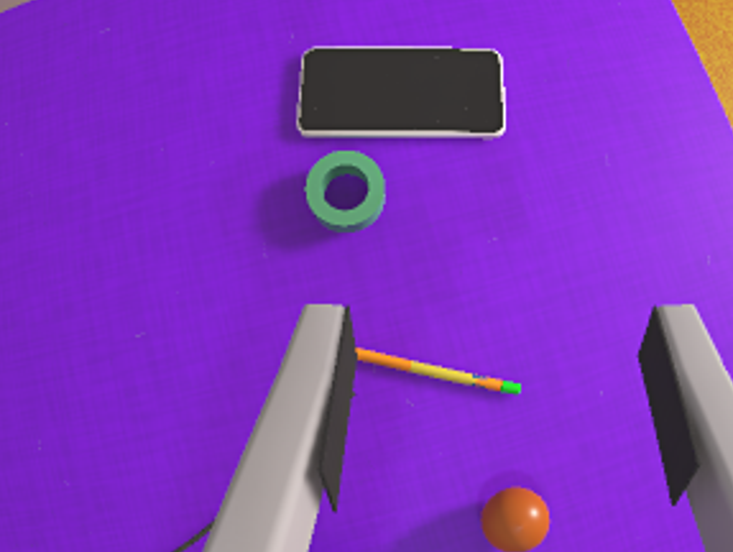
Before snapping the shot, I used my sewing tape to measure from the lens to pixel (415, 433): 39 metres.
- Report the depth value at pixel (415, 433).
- About 0.4 metres, going by the photo. Is 39 metres a typo?
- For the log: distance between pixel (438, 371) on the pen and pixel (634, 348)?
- Estimated: 0.137 metres.
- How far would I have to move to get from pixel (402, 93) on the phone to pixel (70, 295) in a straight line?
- 0.283 metres
